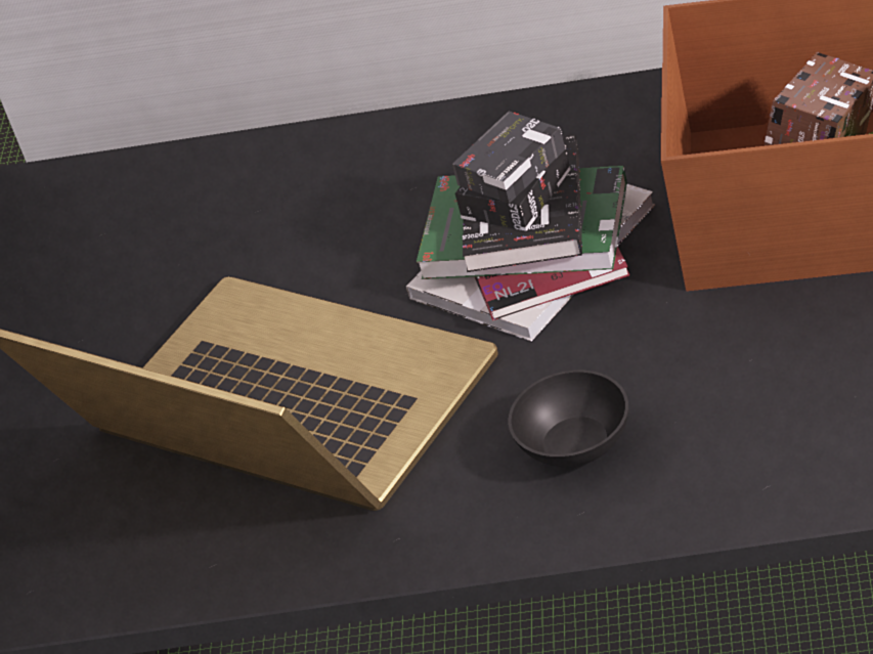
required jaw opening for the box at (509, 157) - 10 centimeters
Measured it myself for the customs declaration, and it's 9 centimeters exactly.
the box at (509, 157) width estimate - 9 centimeters
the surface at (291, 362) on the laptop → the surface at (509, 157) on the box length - 27 centimeters
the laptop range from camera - 217 centimeters
